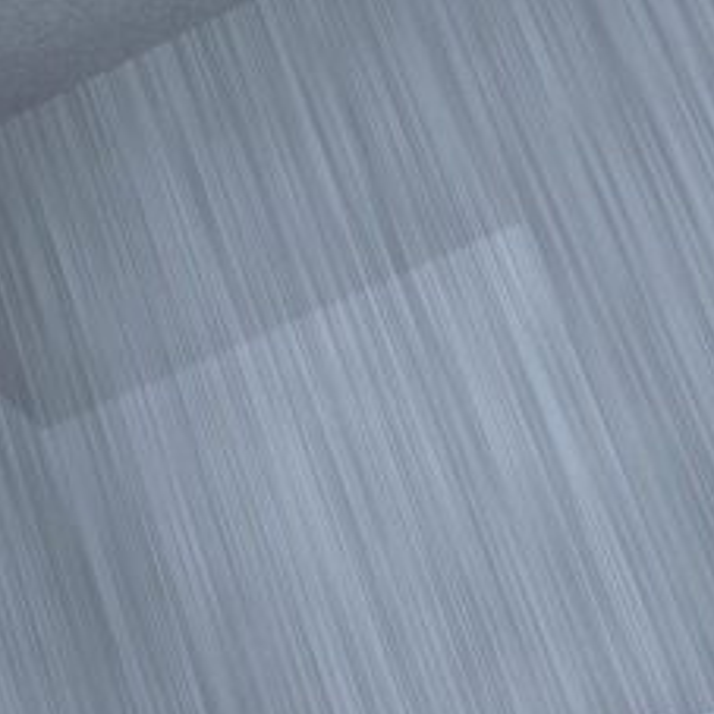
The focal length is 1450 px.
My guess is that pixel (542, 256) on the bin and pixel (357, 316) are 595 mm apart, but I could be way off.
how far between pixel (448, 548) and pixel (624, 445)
Somewhere around 33 mm.
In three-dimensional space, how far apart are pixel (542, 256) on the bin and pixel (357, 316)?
My estimate is 33 mm.
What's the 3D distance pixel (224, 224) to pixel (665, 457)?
Estimated: 83 mm.
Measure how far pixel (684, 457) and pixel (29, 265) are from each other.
About 119 mm, straight-line.
